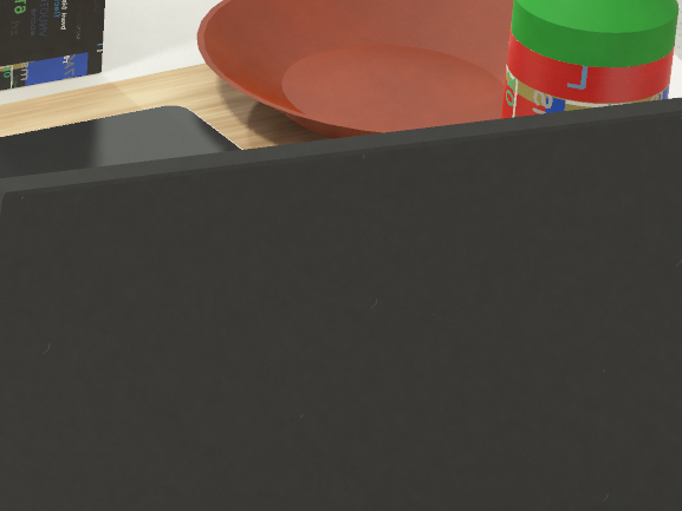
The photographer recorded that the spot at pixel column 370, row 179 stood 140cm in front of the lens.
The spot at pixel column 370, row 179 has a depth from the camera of 140cm.
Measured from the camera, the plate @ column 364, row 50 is 207.4cm away.
